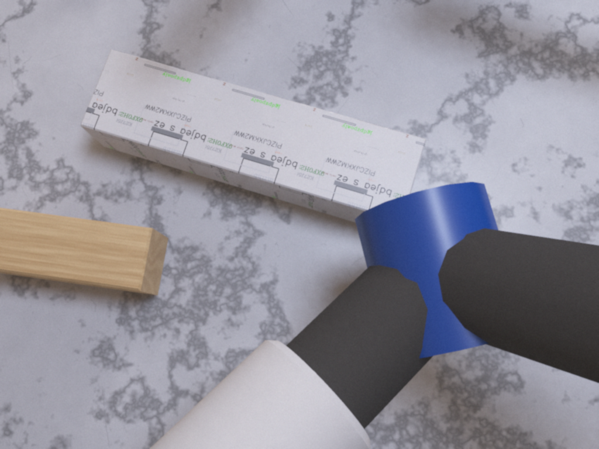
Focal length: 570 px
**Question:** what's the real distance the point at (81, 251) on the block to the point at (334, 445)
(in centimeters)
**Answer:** 17.9 centimeters

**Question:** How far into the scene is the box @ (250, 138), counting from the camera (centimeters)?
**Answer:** 31.2 centimeters

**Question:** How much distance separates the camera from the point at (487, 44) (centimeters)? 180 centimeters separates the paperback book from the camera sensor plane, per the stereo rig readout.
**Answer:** 35.8 centimeters

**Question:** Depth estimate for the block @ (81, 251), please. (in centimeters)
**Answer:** 30.6 centimeters

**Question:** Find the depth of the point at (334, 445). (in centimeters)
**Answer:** 19.7 centimeters

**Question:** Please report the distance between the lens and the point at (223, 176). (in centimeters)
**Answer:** 33 centimeters

